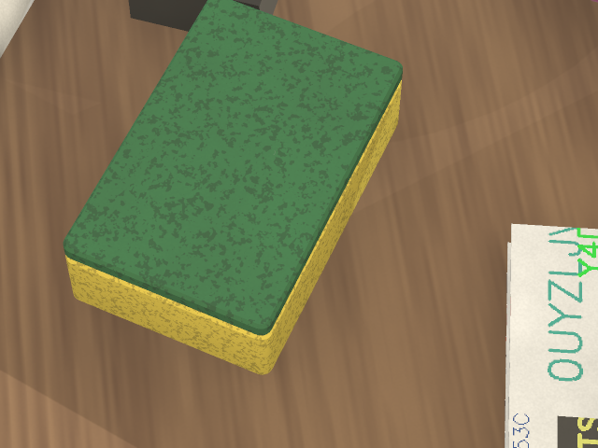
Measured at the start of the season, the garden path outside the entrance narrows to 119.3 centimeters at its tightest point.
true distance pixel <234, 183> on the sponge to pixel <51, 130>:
8 centimeters
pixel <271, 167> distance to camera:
56.1 centimeters
